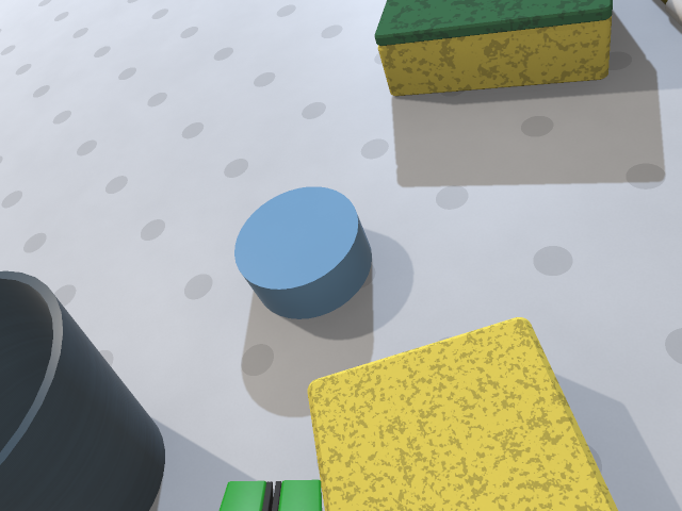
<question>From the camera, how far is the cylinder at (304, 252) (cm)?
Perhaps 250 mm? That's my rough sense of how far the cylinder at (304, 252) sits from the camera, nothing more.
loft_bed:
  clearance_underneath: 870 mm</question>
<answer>23.5 centimetres</answer>
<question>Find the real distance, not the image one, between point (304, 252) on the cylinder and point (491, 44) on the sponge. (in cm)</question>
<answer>13.5 centimetres</answer>
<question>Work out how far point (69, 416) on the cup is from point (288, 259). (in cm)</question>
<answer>10 centimetres</answer>
